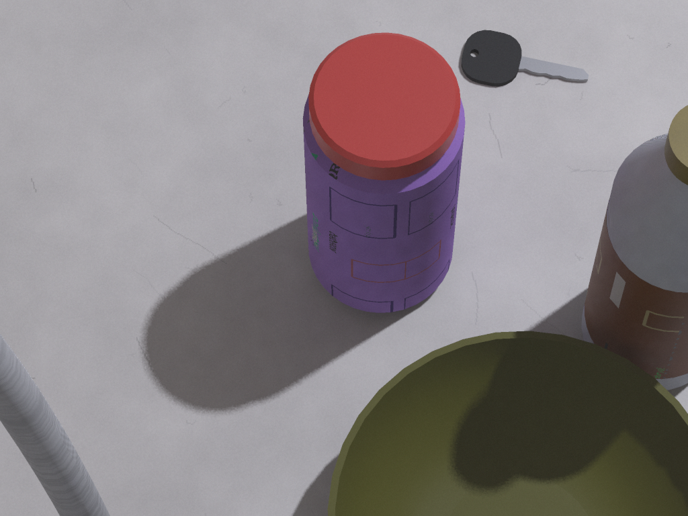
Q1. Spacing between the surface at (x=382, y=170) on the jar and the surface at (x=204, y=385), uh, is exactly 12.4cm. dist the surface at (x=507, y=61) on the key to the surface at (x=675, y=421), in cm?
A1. approximately 15.2cm

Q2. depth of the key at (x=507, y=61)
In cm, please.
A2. approximately 80.2cm

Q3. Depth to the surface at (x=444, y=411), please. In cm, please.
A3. approximately 73.7cm

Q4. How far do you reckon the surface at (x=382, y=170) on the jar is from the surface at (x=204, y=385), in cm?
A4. 12.4cm

